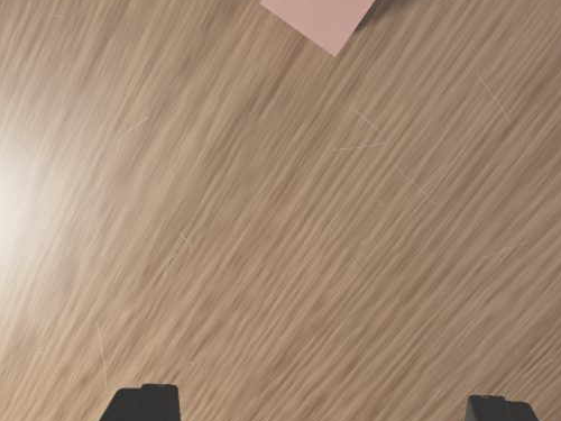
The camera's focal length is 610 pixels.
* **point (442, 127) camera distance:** 0.365 meters
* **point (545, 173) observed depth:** 0.37 meters
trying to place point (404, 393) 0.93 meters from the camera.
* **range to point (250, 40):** 0.356 meters
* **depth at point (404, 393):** 0.447 meters
